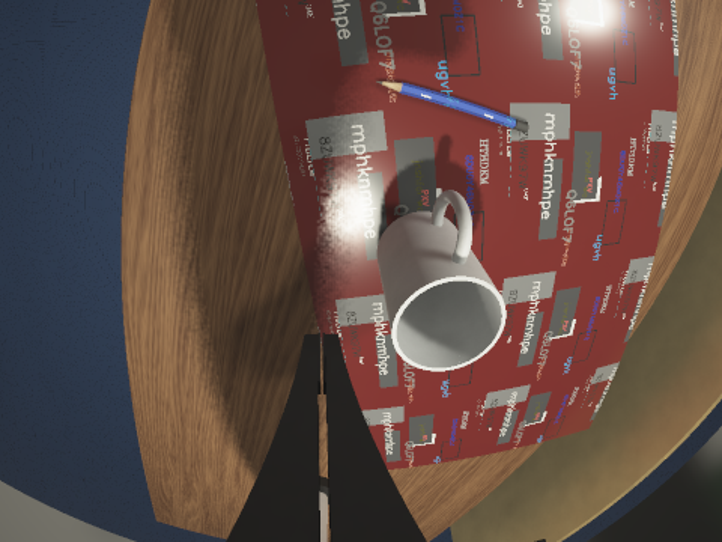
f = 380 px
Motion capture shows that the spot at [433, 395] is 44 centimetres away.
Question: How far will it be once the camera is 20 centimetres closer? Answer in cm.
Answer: 24 centimetres

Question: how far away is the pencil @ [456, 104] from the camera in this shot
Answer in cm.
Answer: 27 centimetres

